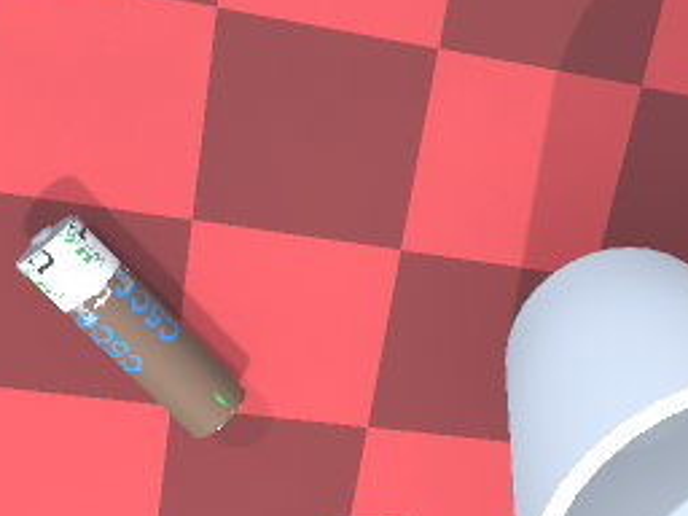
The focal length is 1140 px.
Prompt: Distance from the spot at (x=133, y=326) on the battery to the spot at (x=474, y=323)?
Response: About 7.1cm apart.

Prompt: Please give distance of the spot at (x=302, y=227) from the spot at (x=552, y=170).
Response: 5.3cm

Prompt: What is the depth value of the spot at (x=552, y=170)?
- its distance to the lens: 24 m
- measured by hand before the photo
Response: About 23.5cm, going by the photo. Is 24 m a typo?

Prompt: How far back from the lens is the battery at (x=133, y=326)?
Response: About 23cm.

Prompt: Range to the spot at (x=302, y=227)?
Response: 23.8cm from the camera.

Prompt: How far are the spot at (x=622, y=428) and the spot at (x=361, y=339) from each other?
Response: Looks like 9.2cm.

